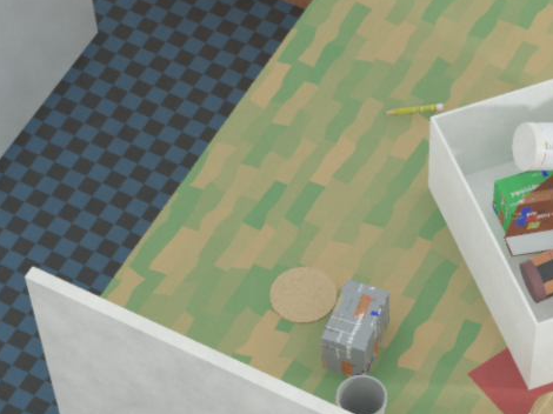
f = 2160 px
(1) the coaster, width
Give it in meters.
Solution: 0.1m
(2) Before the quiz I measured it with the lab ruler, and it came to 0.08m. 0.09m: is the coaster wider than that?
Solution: No
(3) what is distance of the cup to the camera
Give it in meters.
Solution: 2.51m
